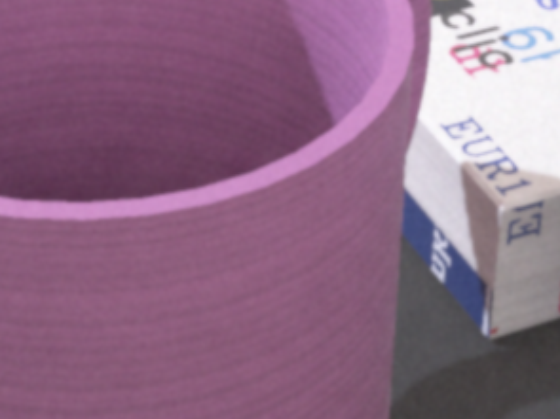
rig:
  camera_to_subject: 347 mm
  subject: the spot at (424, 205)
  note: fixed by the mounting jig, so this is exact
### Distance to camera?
347 mm.

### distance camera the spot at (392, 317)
272 mm.

